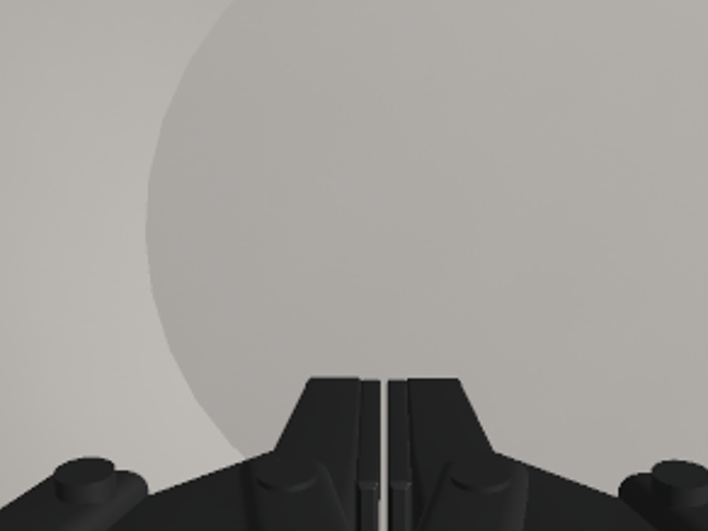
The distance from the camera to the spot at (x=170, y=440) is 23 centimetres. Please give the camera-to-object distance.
23 centimetres
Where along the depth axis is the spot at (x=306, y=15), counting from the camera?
21 centimetres
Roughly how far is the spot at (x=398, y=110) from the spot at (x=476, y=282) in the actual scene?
4 centimetres
